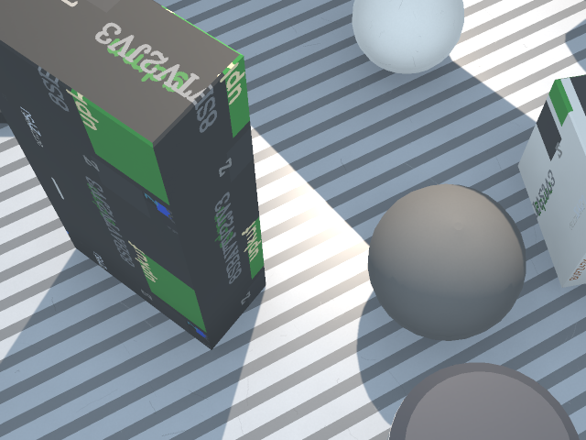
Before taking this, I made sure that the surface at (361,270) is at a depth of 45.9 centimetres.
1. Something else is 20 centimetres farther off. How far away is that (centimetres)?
65.9
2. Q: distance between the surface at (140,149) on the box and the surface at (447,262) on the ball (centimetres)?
16.4
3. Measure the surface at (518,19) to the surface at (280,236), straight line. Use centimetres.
21.4
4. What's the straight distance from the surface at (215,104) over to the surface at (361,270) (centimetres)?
19.6
